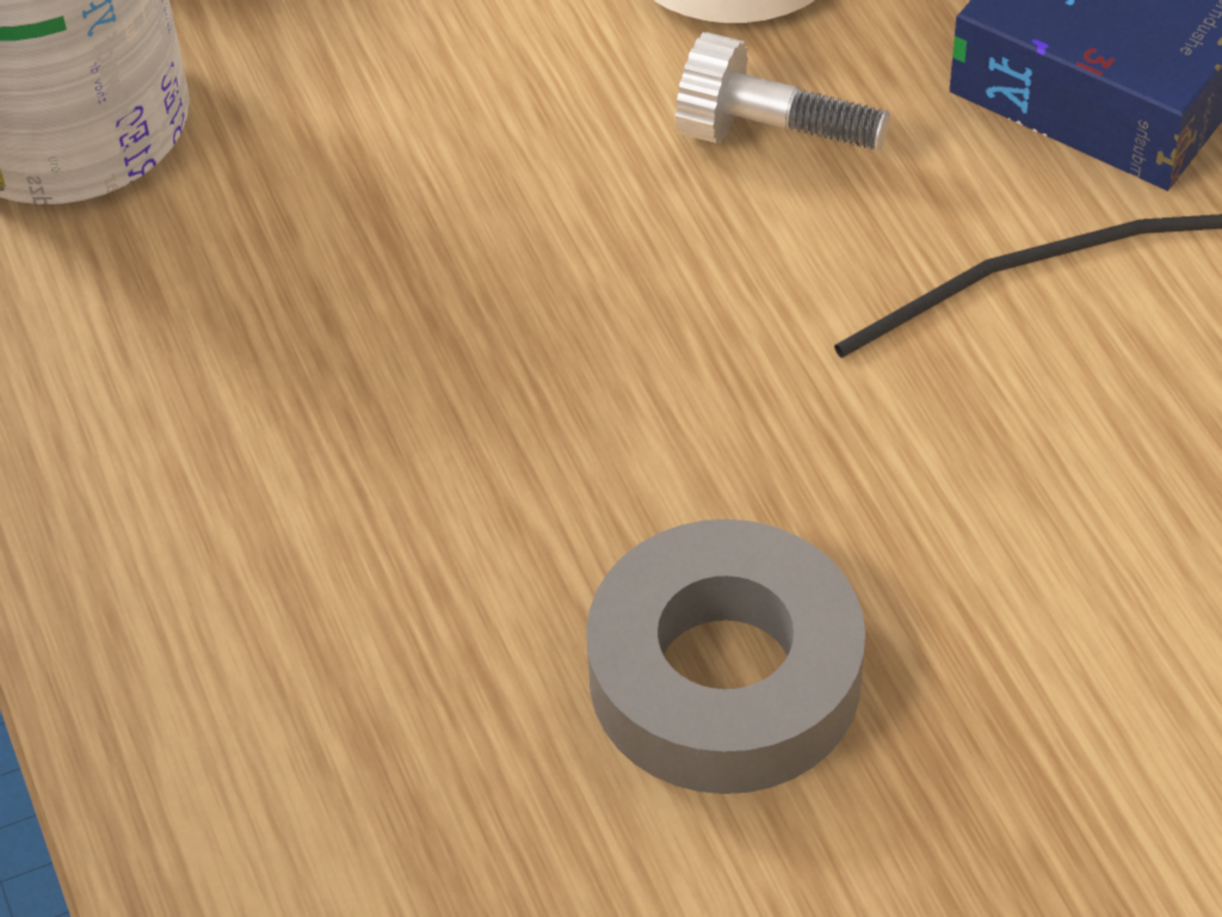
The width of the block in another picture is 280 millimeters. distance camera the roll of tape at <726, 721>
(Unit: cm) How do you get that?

Actual span ≈ 6.4 cm
Endpoints: (588, 656), (863, 656)
Span in pixels = 863 - 588 = 275 px
Focal length ≈ 2810 px
Distance from the camera = focal length × actual span / span in pixels = 2810 × 6.4 / 275 = 65.4 cm
